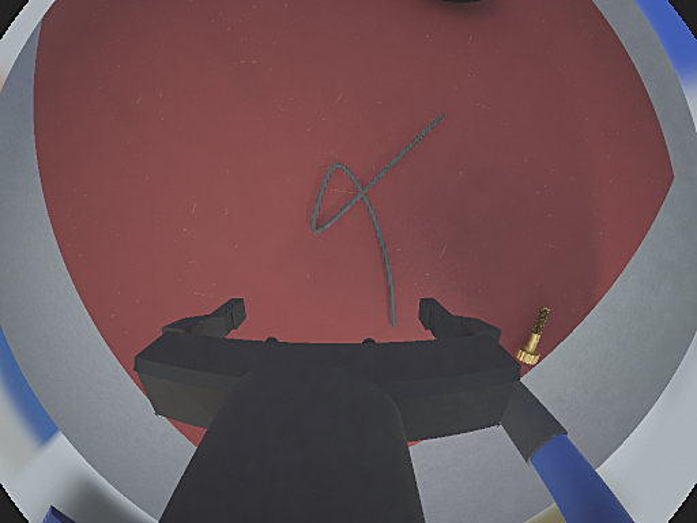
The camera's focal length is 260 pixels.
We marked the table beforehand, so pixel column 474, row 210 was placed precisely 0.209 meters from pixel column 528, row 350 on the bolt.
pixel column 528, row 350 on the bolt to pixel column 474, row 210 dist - 0.209 meters
